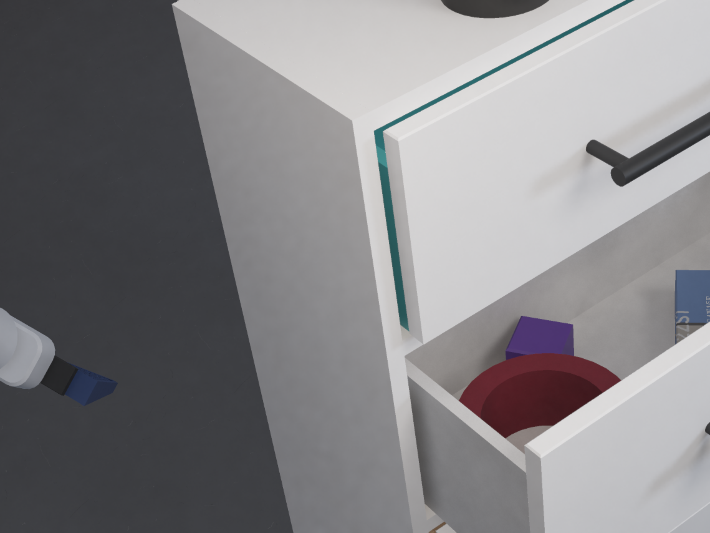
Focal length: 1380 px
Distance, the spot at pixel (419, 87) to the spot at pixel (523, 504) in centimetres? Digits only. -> 22.7
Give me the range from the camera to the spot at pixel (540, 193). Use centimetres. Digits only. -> 72.8
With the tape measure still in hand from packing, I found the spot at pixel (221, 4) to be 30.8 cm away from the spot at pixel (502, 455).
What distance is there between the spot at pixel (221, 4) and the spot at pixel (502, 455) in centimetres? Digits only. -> 30.8
